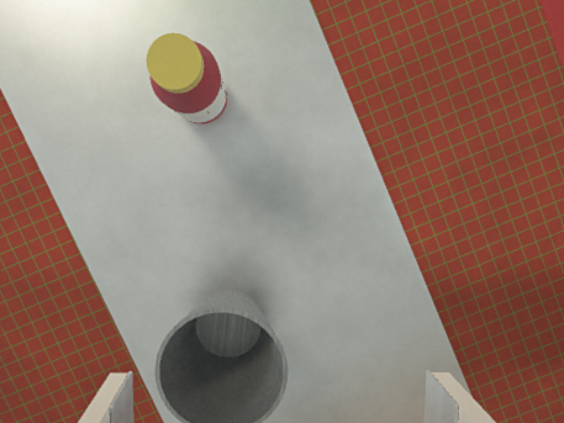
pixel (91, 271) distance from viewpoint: 37.7 cm
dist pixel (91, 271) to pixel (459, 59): 35.9 cm
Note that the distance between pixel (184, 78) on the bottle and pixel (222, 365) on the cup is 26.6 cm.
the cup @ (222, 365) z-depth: 41 cm
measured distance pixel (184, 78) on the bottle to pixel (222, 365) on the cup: 26.6 cm
